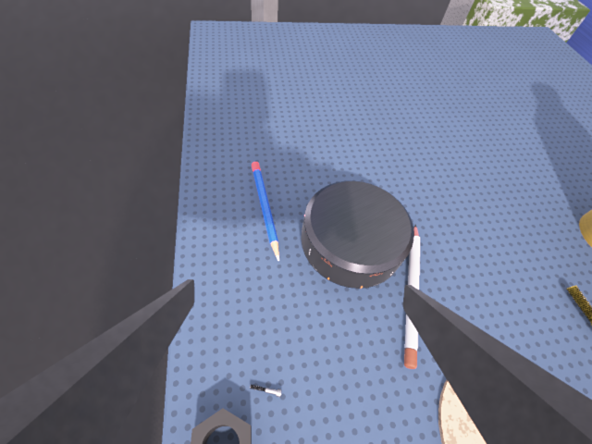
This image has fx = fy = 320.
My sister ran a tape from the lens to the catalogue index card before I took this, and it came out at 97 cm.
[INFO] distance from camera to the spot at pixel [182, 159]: 31.2 cm
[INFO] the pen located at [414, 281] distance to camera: 25 cm
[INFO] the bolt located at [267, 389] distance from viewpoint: 20.4 cm
